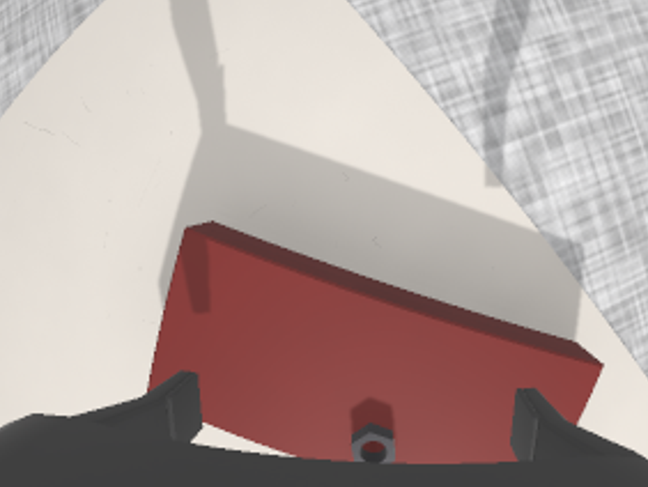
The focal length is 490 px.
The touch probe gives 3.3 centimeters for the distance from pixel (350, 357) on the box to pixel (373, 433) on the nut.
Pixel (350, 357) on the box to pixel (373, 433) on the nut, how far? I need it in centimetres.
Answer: 3.3 cm.
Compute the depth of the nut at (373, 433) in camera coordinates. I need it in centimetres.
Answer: 19 cm.
